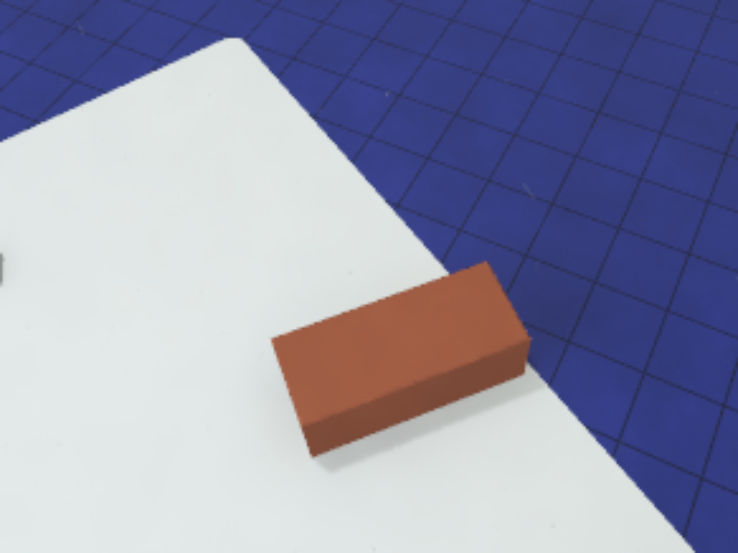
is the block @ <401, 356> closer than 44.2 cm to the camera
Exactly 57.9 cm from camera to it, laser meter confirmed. no
